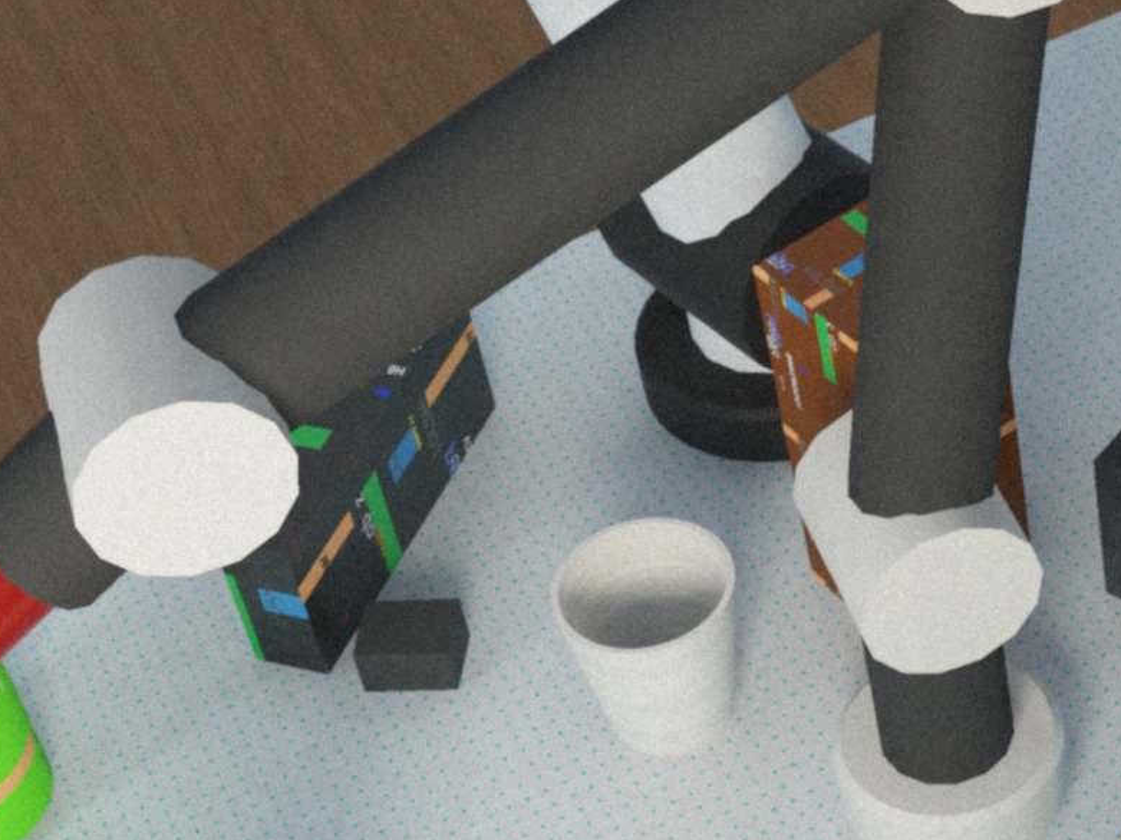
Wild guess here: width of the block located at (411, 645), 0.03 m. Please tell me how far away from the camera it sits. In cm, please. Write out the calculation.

Actual span: about 5.1 cm
Edge pixels: (355, 646), (468, 643)
Span in the image = sqrt((468 - 355)^2 + (646 - 643)^2) = 113 px
Focal length: about 3030 px
Depth = focal length * actual span / span in the image = 3030 * 5.1 / 113 = 136.8 cm
